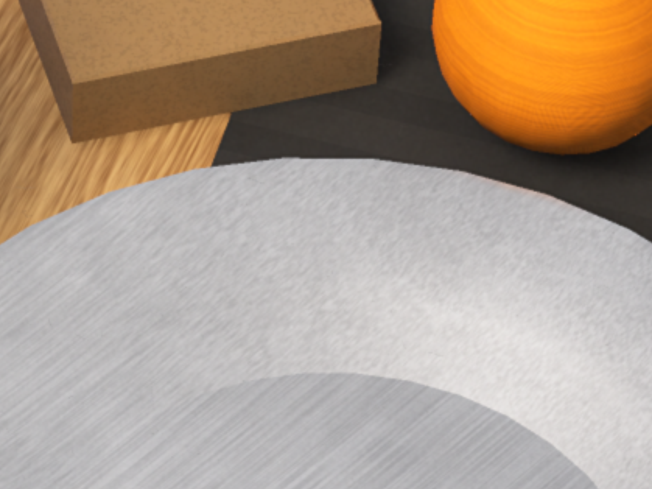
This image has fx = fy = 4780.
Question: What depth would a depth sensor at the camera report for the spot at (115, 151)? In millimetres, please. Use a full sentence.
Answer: The spot at (115, 151) is at a depth of 1195 millimetres.

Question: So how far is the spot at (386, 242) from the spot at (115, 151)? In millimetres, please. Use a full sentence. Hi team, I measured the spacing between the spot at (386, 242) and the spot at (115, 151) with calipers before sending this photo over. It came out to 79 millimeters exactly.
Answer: The vector from the spot at (386, 242) to the spot at (115, 151) has a length of 79 millimetres.

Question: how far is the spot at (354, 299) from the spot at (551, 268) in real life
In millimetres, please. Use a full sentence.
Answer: Going straight from the spot at (551, 268) to the spot at (354, 299) covers 48 millimetres.

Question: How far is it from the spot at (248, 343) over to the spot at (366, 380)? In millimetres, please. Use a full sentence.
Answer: The Euclidean distance from the spot at (248, 343) to the spot at (366, 380) measures 30 millimetres.

